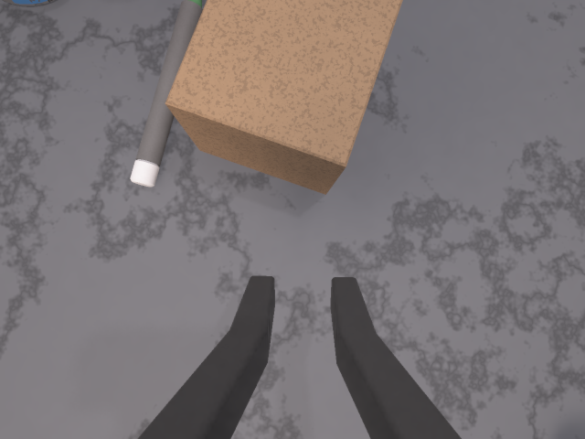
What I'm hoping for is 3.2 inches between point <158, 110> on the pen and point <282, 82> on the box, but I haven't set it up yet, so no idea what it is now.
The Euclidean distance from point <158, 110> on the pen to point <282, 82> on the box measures 2.9 inches.
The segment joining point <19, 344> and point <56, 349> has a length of 0.6 inches.
